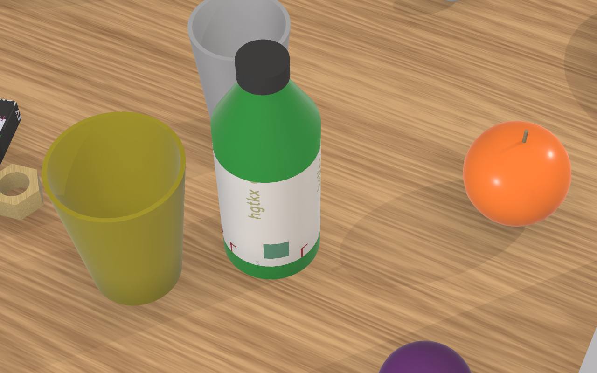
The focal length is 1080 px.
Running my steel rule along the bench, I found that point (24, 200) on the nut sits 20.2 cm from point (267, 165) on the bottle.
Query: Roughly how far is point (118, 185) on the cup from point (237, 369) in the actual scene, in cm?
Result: 14 cm
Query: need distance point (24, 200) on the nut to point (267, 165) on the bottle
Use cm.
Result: 20.2 cm
